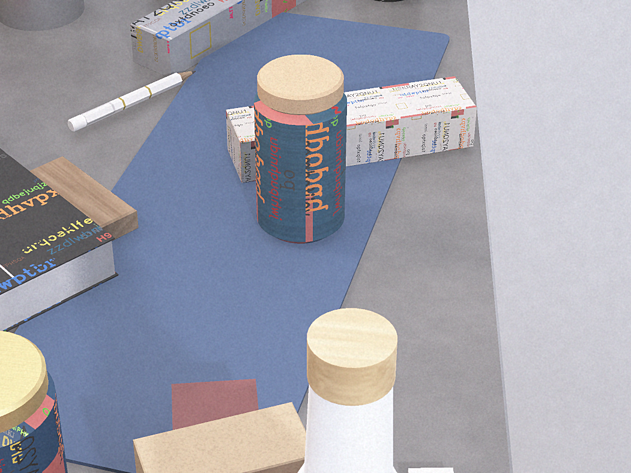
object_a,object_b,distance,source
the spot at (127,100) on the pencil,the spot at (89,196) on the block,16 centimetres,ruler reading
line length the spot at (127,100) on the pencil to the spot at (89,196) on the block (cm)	16
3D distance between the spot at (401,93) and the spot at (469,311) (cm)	23.7
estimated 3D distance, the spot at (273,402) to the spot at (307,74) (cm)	24.2
